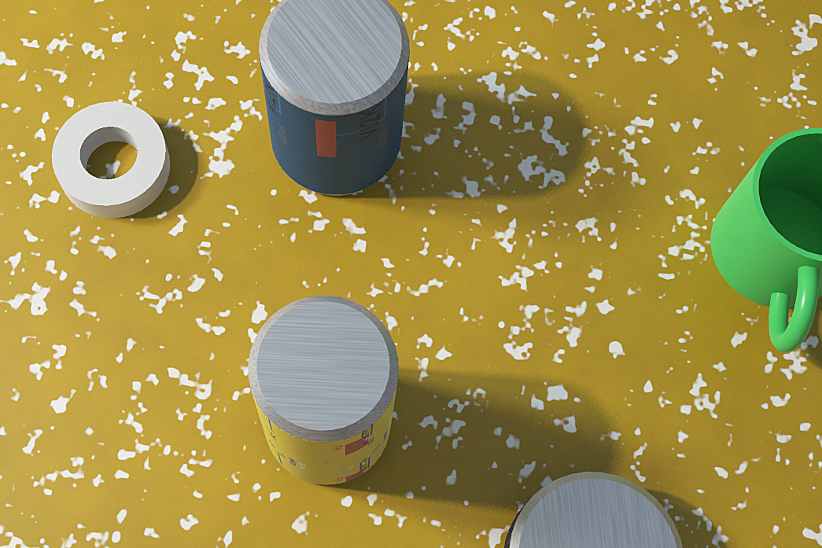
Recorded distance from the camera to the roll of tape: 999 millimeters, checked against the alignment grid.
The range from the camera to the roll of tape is 999 millimeters.
